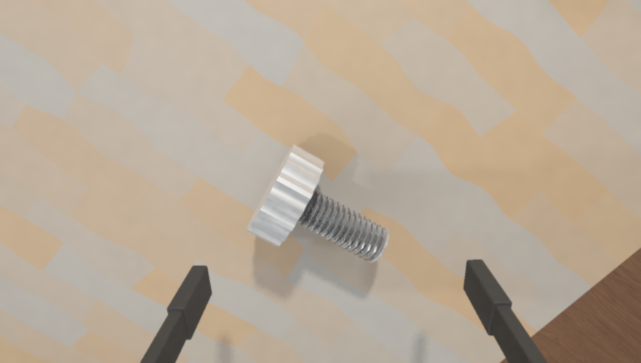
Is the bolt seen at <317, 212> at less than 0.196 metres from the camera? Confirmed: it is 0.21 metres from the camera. No.
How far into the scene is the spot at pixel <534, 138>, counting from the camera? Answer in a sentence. Along the camera's viewing axis, the spot at pixel <534, 138> is 0.235 metres out.
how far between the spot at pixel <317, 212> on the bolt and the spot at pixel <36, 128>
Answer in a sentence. Taking depth into account, the spot at pixel <317, 212> on the bolt and the spot at pixel <36, 128> are 0.189 metres apart.
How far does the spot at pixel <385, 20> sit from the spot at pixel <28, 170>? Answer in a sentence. The Euclidean distance from the spot at pixel <28, 170> to the spot at pixel <385, 20> measures 0.251 metres.
